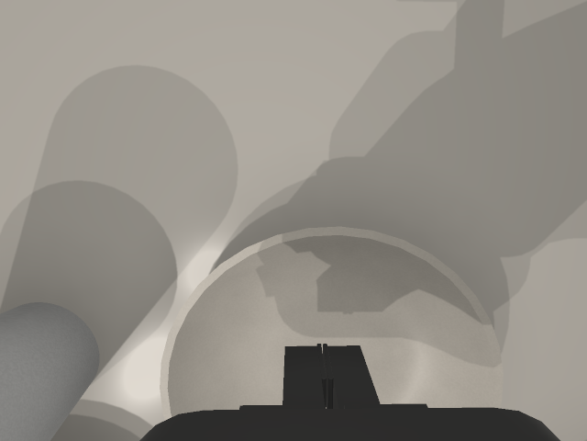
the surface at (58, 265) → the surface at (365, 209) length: 13.2 cm
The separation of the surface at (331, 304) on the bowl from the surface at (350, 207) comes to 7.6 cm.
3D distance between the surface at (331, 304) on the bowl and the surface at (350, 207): 7.6 cm
